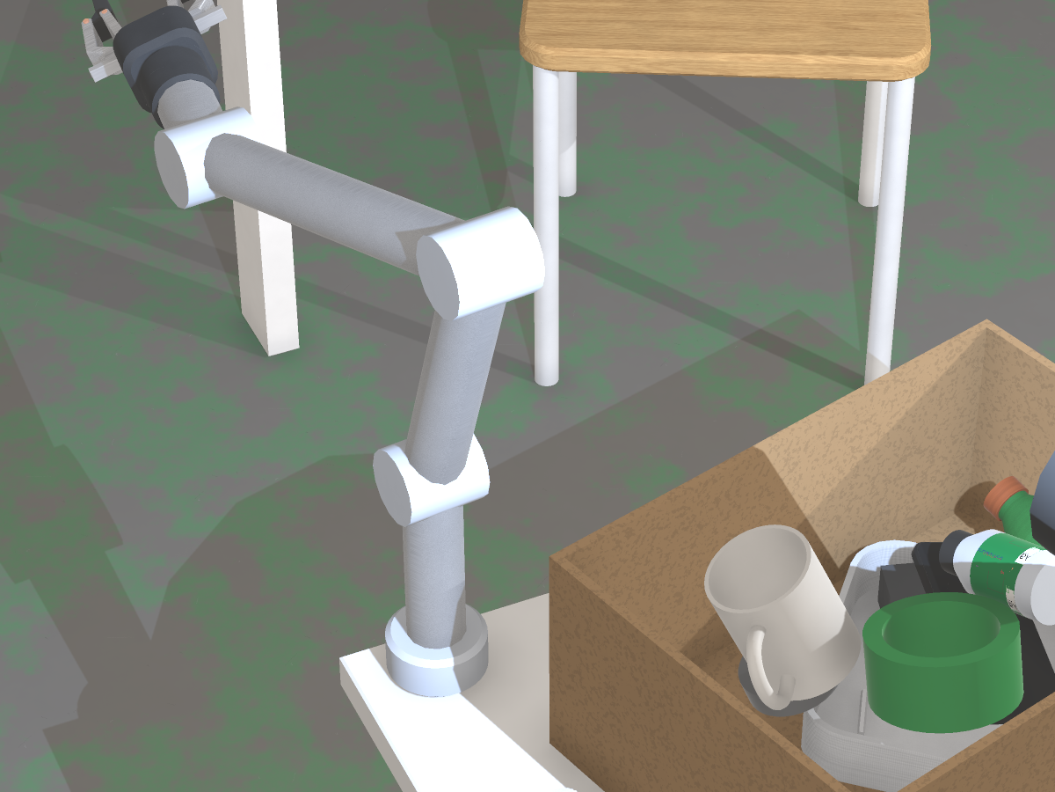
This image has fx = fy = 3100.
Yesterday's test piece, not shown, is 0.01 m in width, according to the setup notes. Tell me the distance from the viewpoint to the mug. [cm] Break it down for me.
Actual size ≈ 7.3 cm
Endpoints: (733, 638), (833, 587)
Apparent size = √((833 - 733)² + (638 - 587)²) = 112 px
Depth = focal length · actual size / apparent size = 3100 · 7.3 / 112 = 202.1 cm
